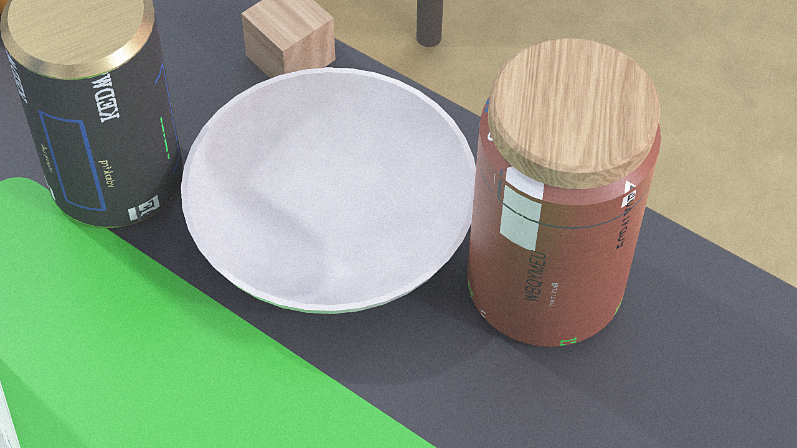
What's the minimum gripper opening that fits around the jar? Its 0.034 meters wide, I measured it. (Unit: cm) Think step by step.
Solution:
Physical size = 3.4 cm, as given
Answer: 3.4 cm
